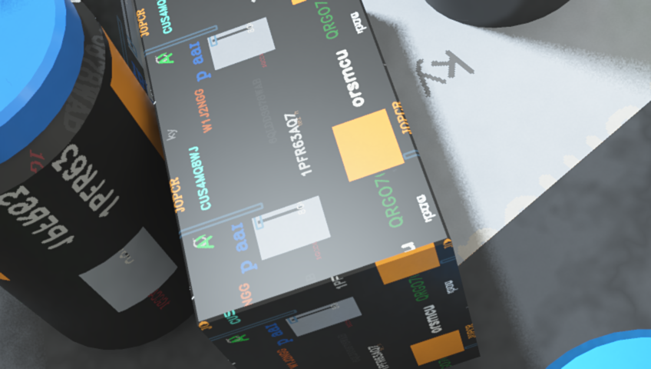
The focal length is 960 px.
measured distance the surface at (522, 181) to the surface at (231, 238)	134 mm.
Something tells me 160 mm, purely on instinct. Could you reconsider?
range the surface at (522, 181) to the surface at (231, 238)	134 mm.
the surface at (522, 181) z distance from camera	351 mm.
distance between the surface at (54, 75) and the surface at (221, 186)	54 mm.
